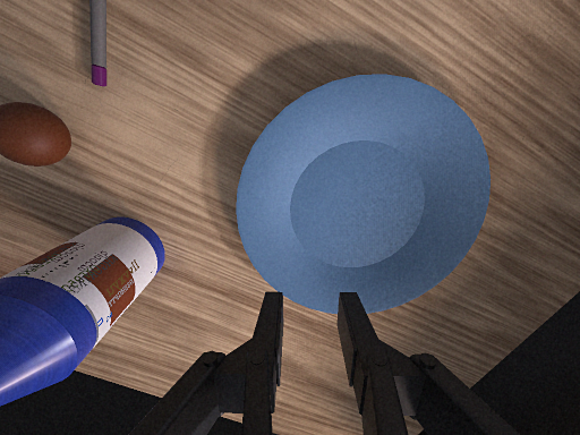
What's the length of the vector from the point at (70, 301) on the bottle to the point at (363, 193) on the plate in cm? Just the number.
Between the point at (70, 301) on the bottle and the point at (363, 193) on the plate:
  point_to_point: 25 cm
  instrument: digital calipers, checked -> 25
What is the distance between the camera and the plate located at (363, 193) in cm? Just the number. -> 25.4
